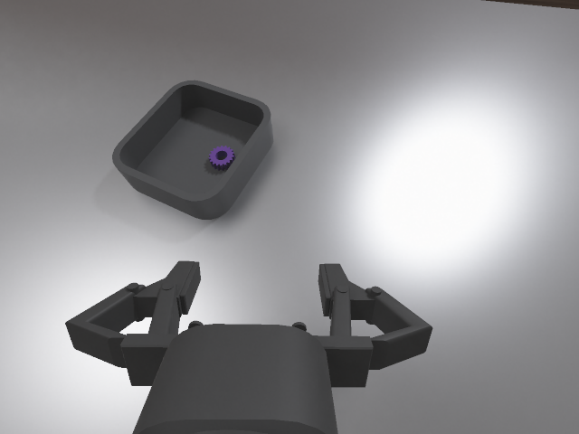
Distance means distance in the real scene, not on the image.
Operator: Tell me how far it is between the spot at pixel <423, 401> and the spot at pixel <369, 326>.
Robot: Looks like 60 mm.
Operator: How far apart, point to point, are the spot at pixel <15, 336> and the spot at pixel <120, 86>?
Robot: It's about 292 mm.
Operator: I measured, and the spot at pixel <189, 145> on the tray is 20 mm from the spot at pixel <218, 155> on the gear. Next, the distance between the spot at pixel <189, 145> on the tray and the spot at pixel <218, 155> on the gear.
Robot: Straight line: 20 mm.
